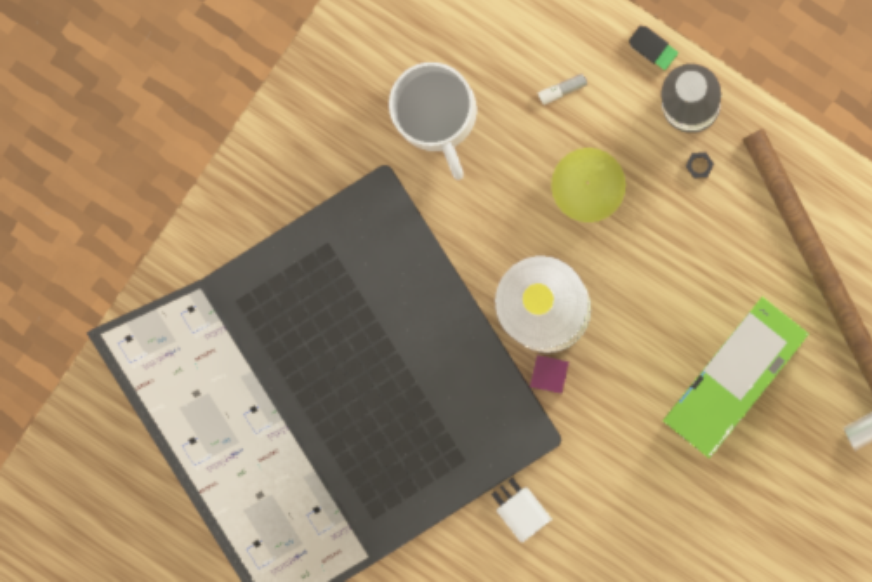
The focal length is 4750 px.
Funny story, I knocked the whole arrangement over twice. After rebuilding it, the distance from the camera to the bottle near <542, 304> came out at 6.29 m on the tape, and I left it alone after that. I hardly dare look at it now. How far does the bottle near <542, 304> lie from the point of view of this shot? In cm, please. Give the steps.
Depth: about 629.0 cm (from the question)
So the depth is 629.0 cm.
